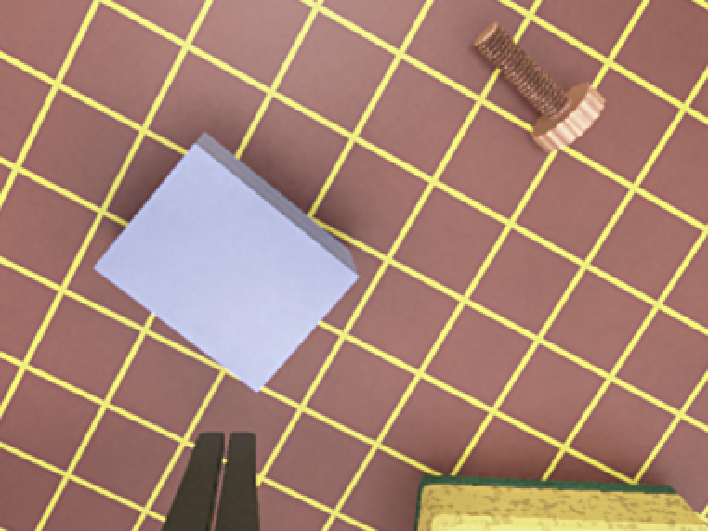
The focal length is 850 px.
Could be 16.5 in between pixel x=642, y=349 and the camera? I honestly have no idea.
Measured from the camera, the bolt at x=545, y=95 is 10.6 in away.
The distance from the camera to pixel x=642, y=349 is 12.2 in.
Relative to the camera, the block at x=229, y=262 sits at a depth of 10 in.
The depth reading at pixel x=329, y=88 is 10.9 in.
